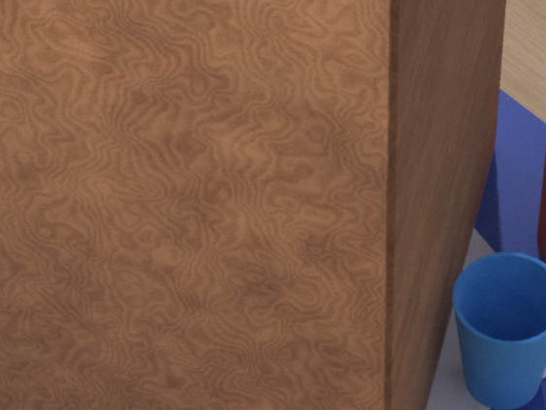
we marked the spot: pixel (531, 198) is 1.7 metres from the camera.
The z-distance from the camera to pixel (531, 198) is 1.7 metres.
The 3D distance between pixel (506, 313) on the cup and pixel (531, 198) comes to 0.146 metres.
